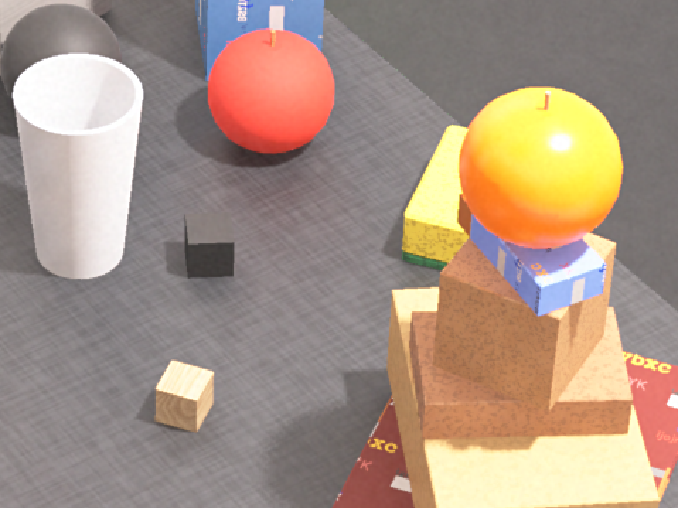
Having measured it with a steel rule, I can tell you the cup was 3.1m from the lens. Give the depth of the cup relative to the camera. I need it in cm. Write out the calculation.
Depth ≈ 310.0 cm (your figure)
Answer: 310.0 cm
